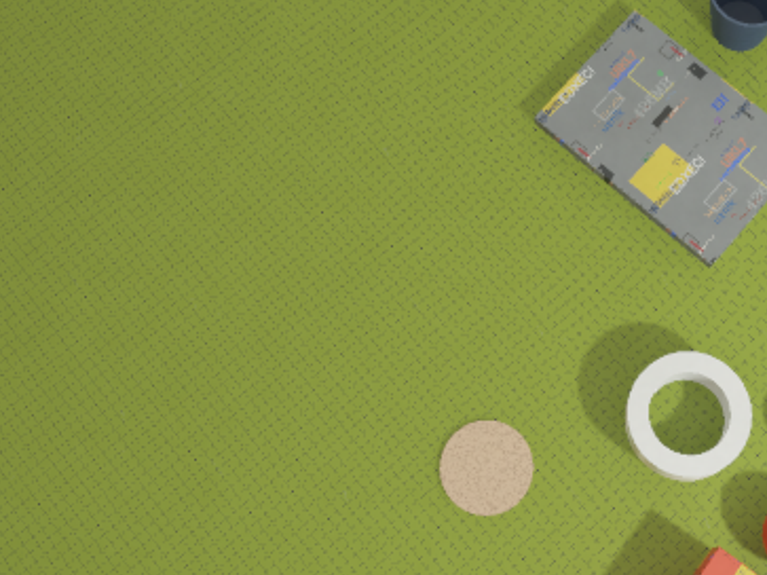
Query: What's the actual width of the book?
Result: ~0.16 m
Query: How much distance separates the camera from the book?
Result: ~1.32 m
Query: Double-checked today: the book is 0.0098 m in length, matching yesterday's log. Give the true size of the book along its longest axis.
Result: It looks closer to 0.23 m, so I'd double-check that 0.0098 m.
